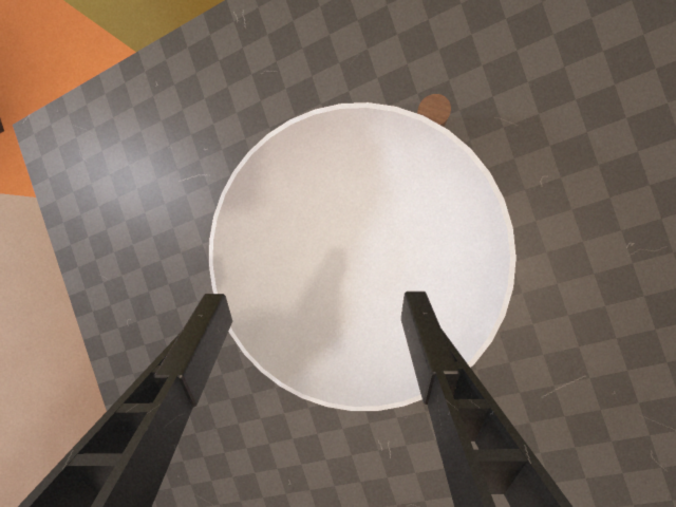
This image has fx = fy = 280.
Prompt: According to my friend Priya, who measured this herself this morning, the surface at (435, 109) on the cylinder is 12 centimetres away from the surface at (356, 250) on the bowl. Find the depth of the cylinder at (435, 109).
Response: 19.4 centimetres.

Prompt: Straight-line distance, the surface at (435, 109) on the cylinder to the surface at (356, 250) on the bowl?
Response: 12 centimetres.

